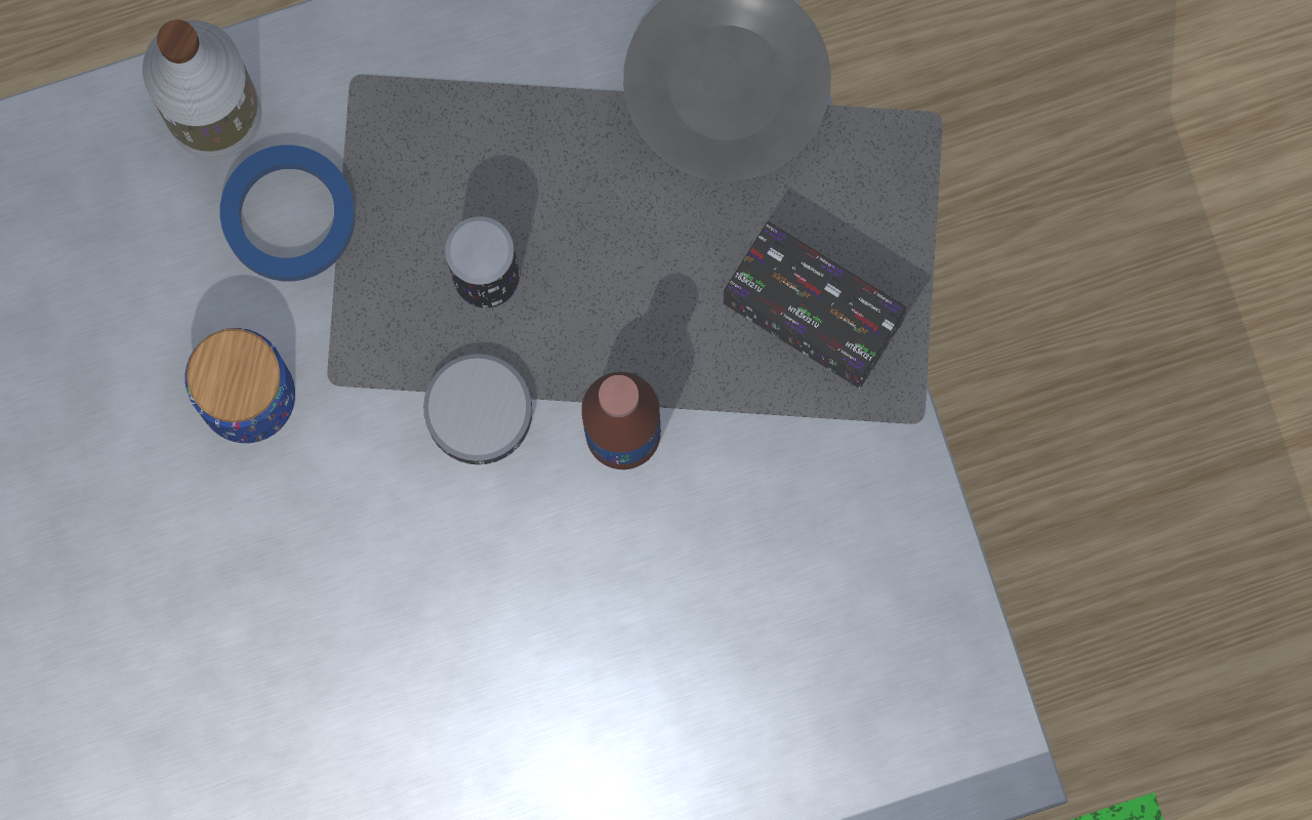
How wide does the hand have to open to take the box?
For the box, the width is 0.07m.
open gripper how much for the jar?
For the jar, the width is 0.08m.
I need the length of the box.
The overall length of the box works out to 0.13m.
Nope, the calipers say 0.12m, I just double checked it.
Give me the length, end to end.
The overall length of the box works out to 0.12m.
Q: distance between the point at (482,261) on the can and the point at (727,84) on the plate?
Taking depth into account, the point at (482,261) on the can and the point at (727,84) on the plate are 0.26m apart.
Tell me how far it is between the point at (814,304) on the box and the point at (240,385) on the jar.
A straight line from the point at (814,304) on the box to the point at (240,385) on the jar would be 0.41m long.
